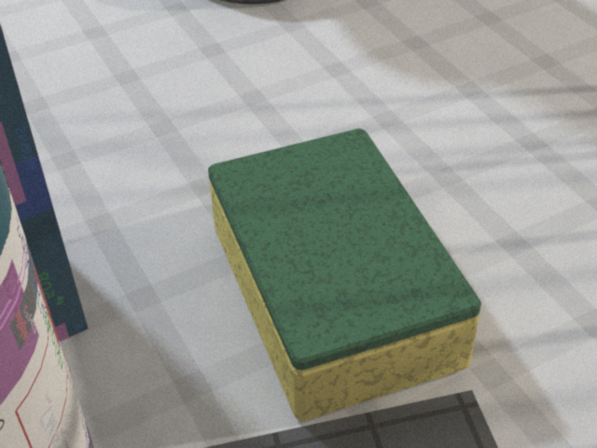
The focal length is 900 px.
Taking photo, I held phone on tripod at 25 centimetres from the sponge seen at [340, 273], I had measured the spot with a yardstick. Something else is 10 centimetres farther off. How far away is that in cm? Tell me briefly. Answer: It works out to 35 centimetres.
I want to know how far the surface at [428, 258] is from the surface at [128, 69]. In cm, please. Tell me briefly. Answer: It comes to 17.6 centimetres.
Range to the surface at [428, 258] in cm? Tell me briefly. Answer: It's 25.3 centimetres away.
